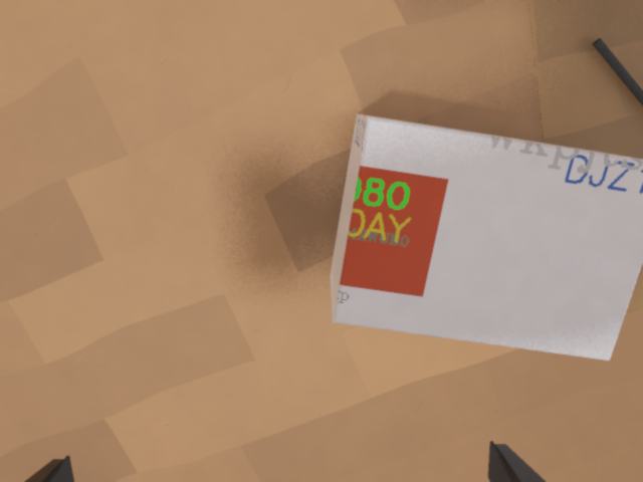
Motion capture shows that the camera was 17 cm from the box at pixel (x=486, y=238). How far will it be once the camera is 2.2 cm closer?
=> 14.8 cm
